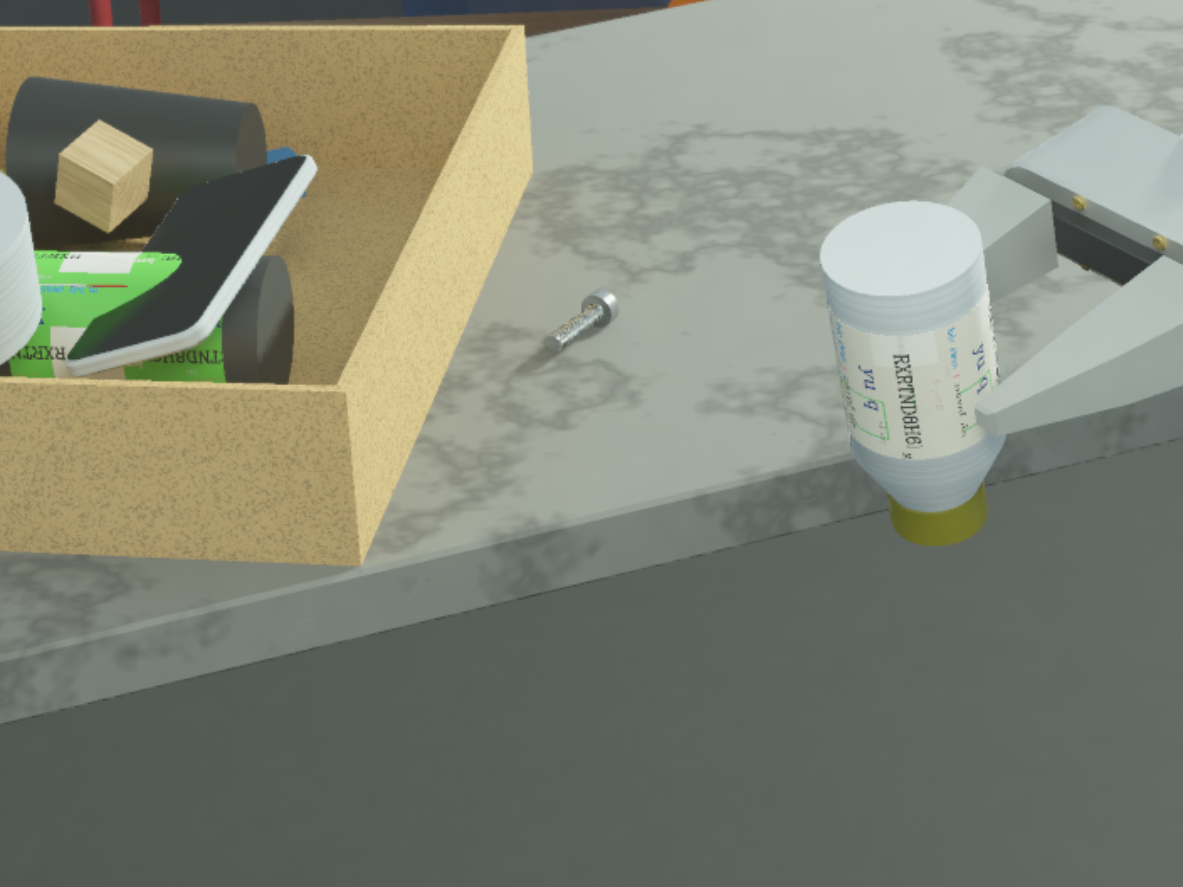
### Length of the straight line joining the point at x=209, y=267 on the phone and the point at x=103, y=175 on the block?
I'd say 5.1 inches.

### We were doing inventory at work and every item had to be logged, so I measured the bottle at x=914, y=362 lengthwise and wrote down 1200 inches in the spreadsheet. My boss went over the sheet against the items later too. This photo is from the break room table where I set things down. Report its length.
That 1200 inches doesn't fit this picture. I'd estimate 4.4 inches.

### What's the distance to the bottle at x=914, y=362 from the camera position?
Estimated at 41.5 inches.

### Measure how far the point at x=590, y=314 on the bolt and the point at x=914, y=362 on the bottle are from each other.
Straight line: 19.1 inches.

